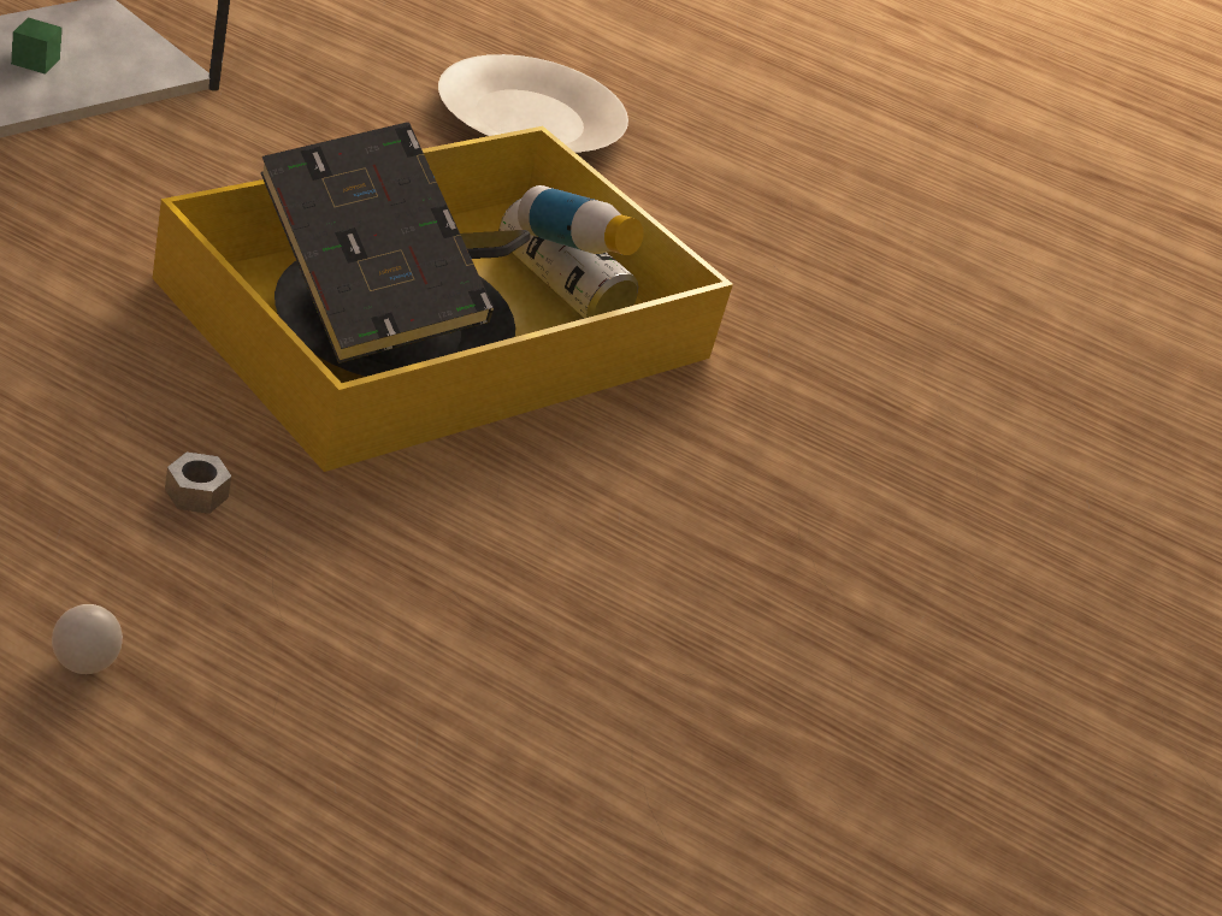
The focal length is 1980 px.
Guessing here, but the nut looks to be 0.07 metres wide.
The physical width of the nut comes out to 0.04 metres.
